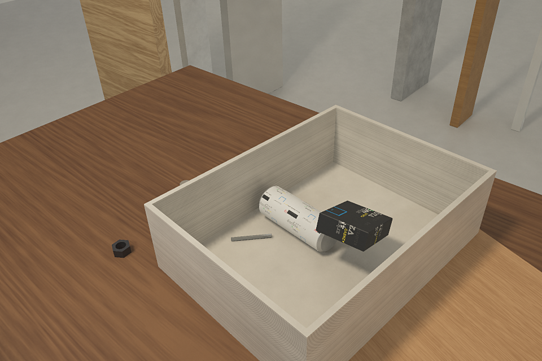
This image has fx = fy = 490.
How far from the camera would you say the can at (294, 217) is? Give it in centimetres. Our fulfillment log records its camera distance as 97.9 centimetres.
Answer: The camera is 97.9 centimetres from the can at (294, 217).
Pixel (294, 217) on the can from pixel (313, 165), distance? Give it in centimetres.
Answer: I get 24.3 centimetres.
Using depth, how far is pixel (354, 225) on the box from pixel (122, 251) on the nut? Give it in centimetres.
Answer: 46.8 centimetres
